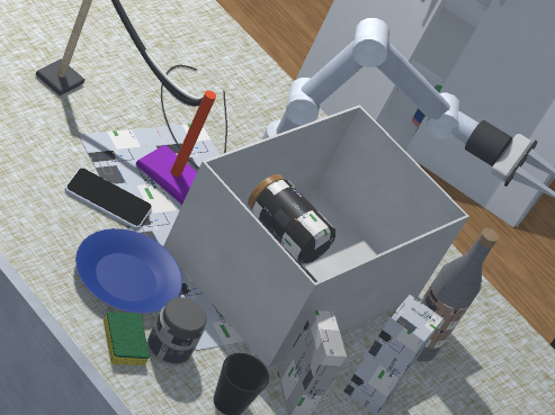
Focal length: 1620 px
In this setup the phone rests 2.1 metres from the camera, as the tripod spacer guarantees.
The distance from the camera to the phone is 2.1 metres.
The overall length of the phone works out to 0.11 metres.
